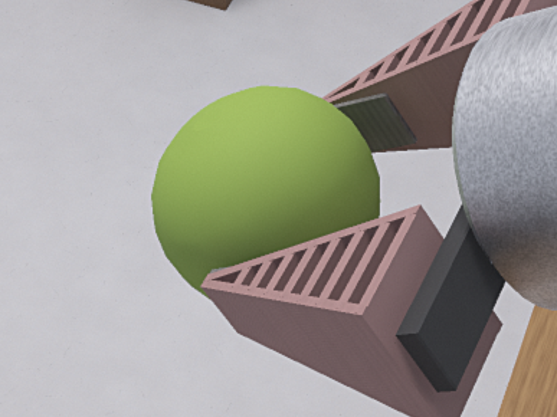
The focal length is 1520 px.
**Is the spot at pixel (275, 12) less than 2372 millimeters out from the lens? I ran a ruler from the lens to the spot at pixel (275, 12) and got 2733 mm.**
no

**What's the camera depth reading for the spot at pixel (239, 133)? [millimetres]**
approximately 510 millimeters

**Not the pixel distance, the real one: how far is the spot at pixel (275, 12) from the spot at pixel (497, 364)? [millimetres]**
approximately 846 millimeters

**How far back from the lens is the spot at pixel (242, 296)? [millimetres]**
approximately 482 millimeters

